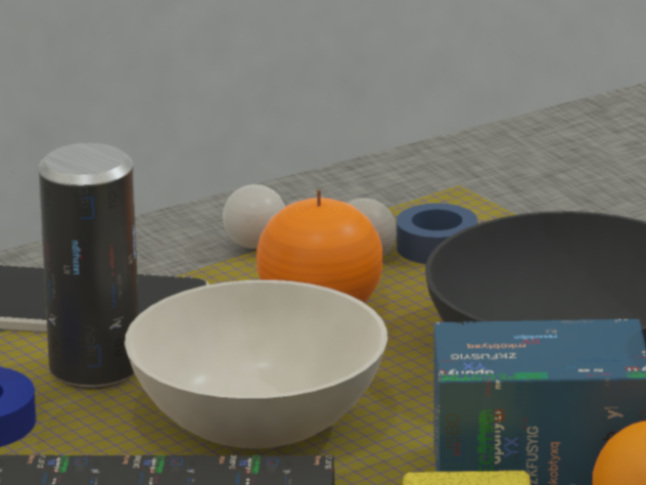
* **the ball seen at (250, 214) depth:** 1.98 meters.
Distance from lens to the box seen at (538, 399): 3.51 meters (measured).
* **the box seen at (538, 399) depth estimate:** 3.51 meters.
